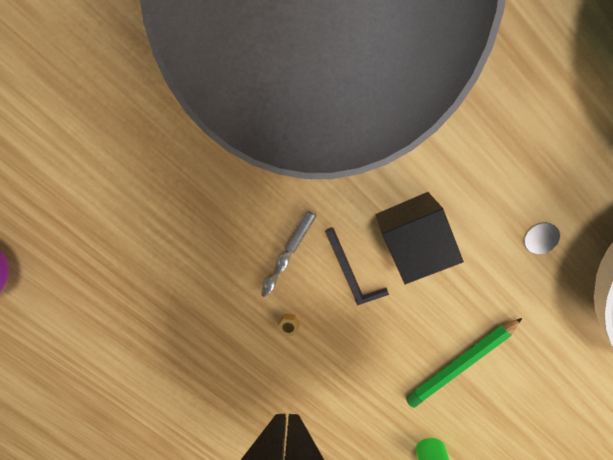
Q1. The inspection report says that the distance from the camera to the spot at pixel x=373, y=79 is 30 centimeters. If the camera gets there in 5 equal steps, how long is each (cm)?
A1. 6 centimeters

